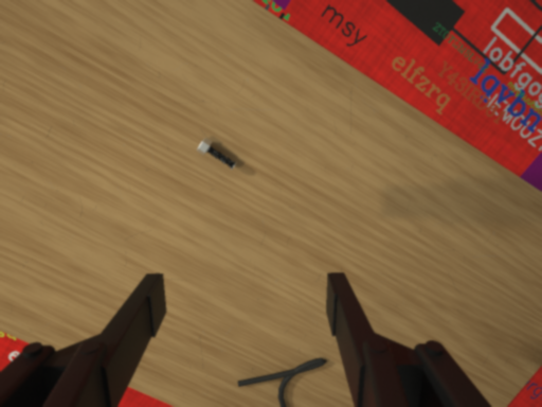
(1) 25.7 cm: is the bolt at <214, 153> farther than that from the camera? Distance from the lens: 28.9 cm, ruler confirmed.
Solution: yes
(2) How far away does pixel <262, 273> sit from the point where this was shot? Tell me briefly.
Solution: The z-distance from the camera to pixel <262, 273> is 32.4 cm.
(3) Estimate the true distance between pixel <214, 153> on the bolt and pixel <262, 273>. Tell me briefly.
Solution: Between pixel <214, 153> on the bolt and pixel <262, 273>, the distance is 10.8 cm.
